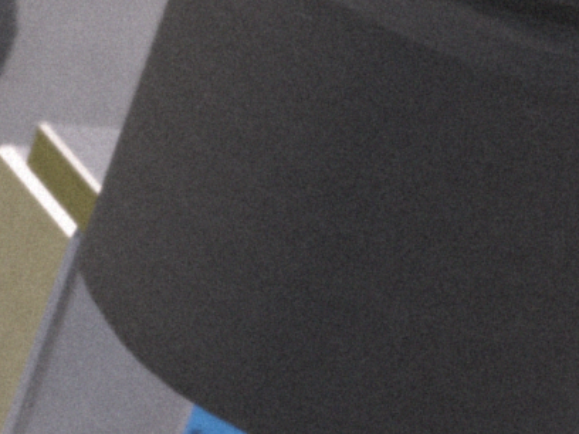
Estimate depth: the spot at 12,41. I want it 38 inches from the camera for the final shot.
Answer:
34 inches
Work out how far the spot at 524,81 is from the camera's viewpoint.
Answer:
13.4 inches
